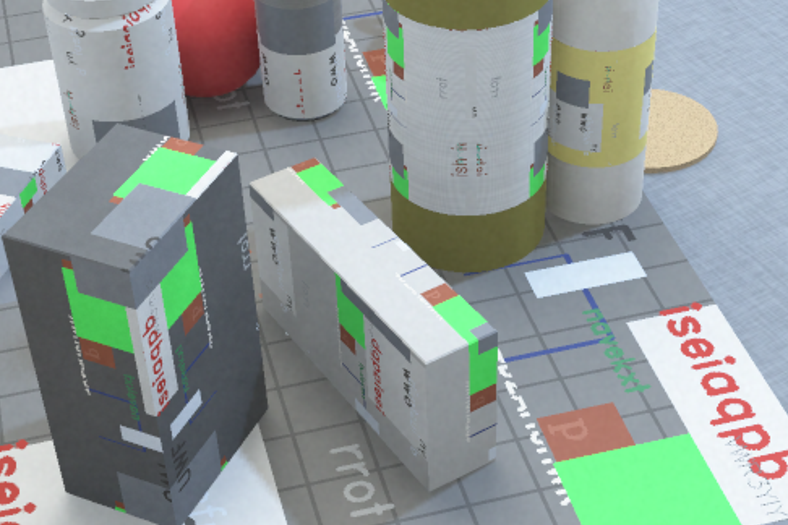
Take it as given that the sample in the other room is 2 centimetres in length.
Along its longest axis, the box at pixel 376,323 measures 18.3 centimetres.
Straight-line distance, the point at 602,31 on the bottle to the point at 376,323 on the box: 21.4 centimetres.
